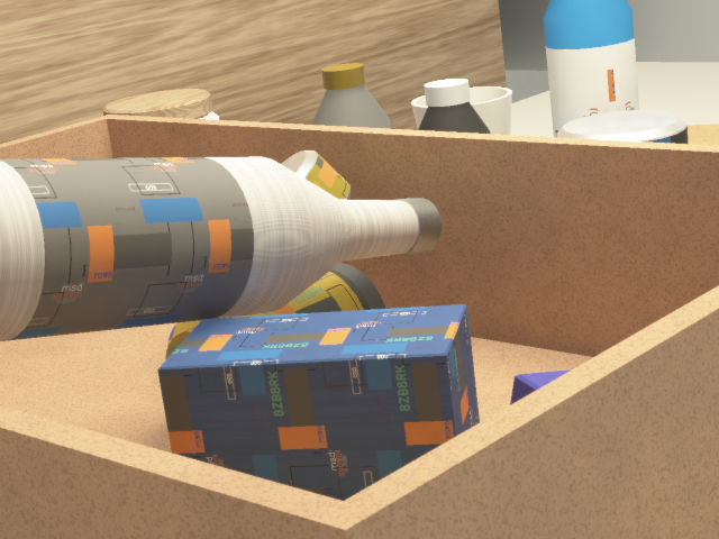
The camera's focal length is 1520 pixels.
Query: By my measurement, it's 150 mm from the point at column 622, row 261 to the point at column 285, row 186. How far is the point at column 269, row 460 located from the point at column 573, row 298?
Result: 188 mm
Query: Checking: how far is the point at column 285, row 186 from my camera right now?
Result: 562 mm
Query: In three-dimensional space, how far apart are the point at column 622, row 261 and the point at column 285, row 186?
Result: 150 mm
